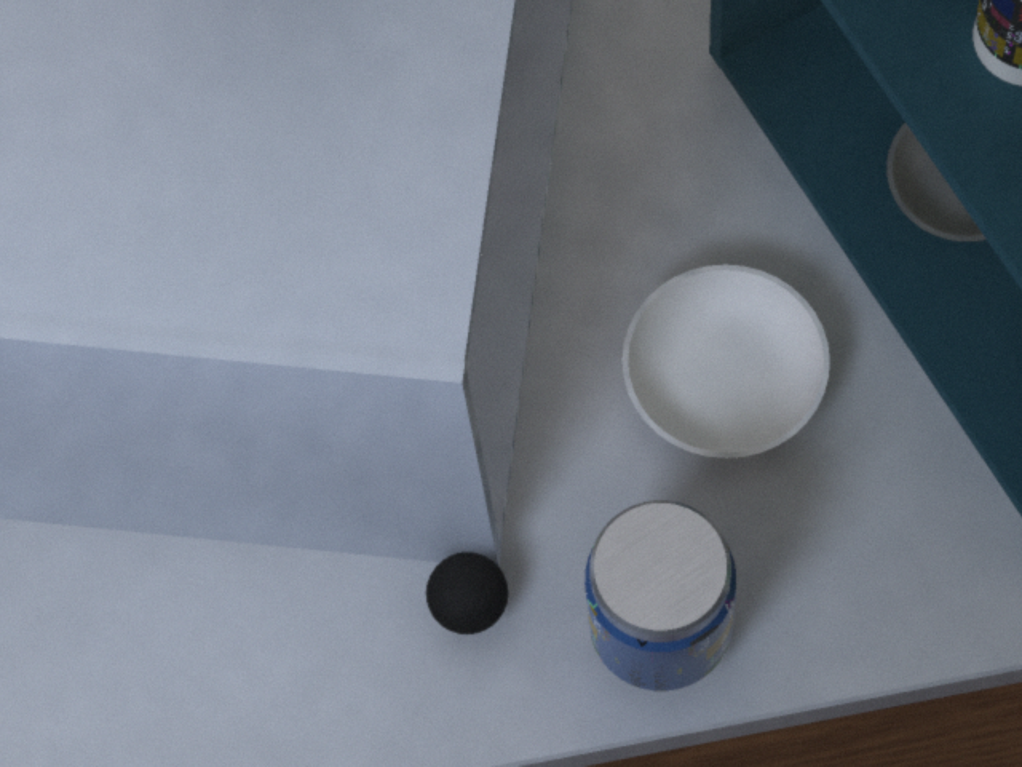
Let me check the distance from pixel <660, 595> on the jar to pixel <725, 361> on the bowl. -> I get 0.6 ft.
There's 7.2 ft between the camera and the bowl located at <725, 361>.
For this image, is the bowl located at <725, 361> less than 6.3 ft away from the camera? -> No.
